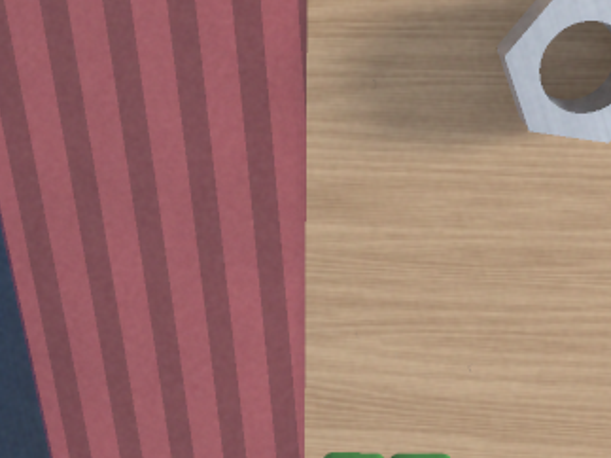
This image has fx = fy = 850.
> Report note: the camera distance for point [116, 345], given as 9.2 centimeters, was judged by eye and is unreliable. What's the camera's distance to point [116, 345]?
25 centimeters
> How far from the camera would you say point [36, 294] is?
24.7 centimeters
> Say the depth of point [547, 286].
23.1 centimeters
